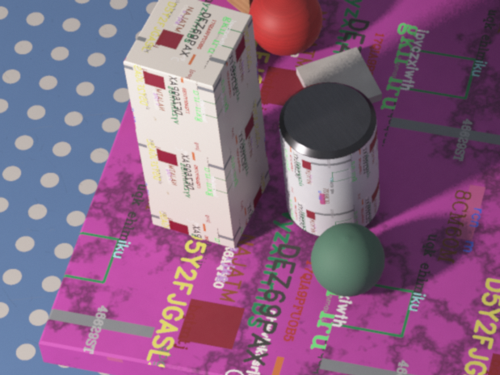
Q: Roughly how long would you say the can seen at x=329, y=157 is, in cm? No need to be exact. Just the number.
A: 11
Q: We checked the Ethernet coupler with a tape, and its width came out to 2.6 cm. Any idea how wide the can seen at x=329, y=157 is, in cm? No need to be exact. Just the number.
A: 7
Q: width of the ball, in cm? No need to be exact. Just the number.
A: 6
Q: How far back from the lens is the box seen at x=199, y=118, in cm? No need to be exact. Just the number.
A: 164
